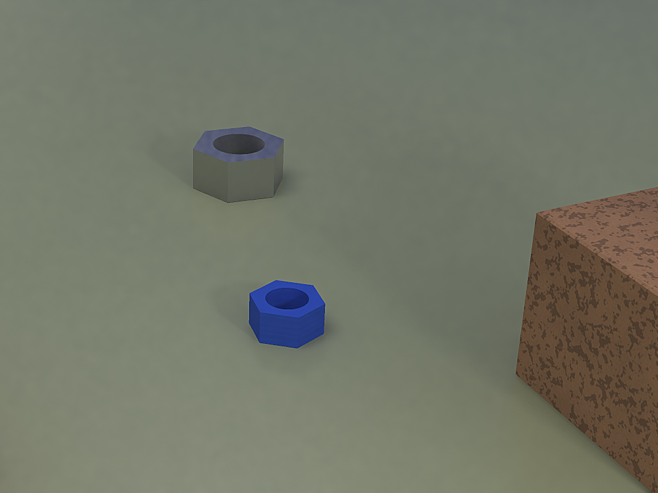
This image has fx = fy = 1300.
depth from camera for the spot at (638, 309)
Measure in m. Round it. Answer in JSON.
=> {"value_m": 0.41}
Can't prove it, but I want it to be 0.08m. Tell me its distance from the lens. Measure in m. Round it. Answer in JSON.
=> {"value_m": 0.41}
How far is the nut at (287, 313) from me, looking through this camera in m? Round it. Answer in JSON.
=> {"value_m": 0.48}
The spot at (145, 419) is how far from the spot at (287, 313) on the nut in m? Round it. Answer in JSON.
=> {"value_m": 0.07}
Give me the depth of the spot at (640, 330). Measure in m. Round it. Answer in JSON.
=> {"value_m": 0.41}
